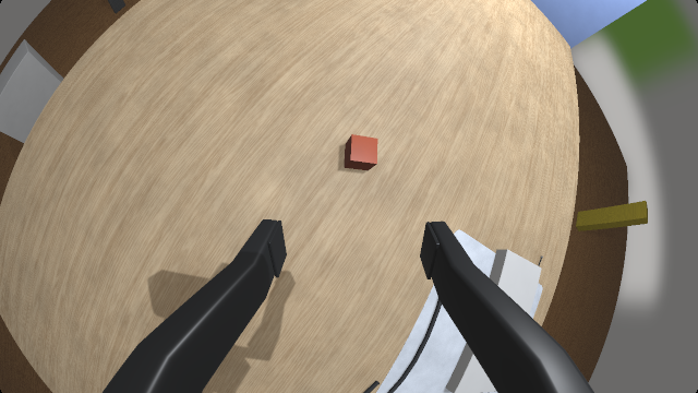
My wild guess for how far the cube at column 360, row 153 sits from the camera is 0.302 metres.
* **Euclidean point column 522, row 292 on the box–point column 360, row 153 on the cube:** 0.33 metres
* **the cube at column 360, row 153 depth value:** 0.258 metres
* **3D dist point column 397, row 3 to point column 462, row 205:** 0.38 metres
